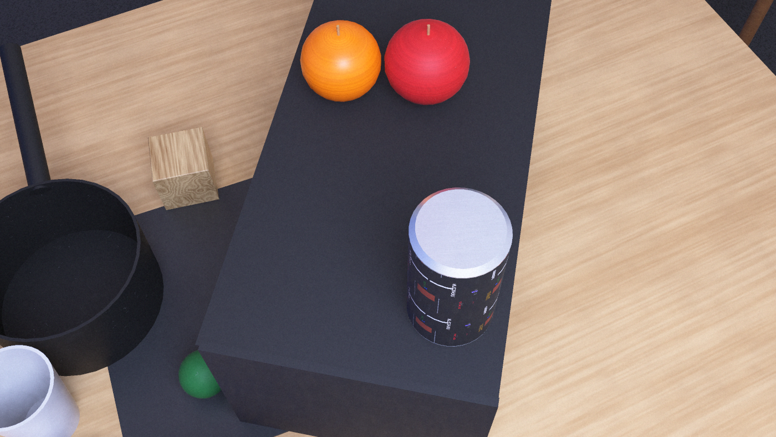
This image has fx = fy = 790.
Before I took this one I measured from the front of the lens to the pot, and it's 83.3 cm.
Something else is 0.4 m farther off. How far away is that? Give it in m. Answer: 1.233 m.
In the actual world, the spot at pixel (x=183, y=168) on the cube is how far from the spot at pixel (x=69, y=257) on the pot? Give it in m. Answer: 0.154 m.
